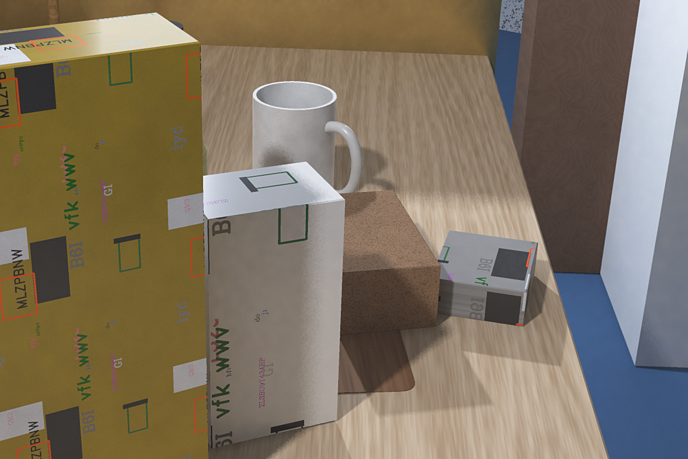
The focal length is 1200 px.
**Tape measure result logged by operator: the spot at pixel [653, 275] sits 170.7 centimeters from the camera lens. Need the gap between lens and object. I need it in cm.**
170.7 centimeters.

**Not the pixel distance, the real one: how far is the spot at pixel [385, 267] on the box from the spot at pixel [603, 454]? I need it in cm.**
Approx. 16.8 centimeters.

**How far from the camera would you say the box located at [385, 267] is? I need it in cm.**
Approx. 71 centimeters.

